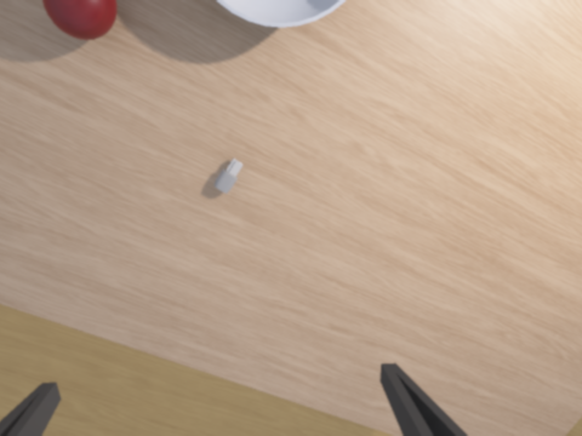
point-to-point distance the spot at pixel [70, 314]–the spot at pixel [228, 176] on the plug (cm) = 24.3
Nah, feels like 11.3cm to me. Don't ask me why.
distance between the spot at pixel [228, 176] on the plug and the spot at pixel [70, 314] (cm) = 24.3
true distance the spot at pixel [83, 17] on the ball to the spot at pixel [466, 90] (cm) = 37.1
